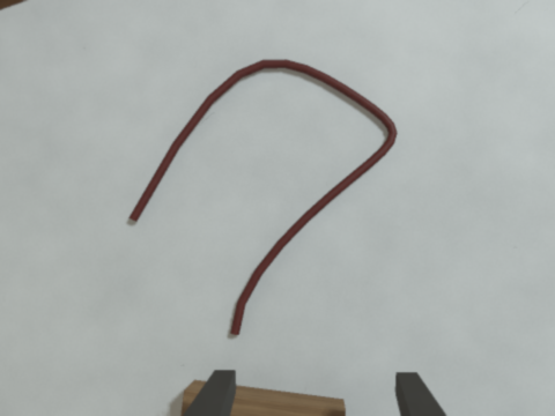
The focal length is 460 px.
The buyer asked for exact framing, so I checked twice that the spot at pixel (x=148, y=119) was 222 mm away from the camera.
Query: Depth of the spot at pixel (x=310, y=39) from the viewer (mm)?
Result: 219
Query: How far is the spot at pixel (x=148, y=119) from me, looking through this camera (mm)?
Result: 222
